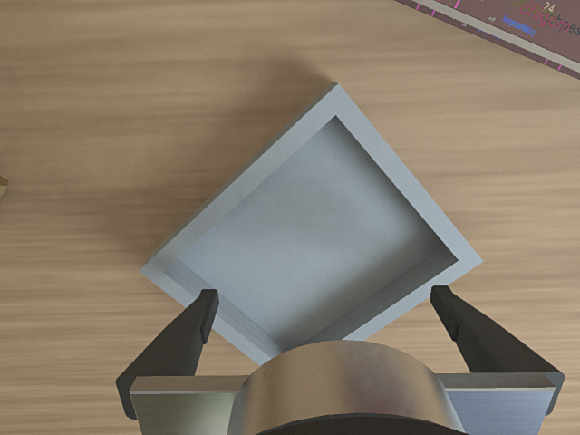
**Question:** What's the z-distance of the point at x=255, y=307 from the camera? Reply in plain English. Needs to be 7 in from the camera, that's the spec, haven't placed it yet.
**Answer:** Maybe 7.3 in.

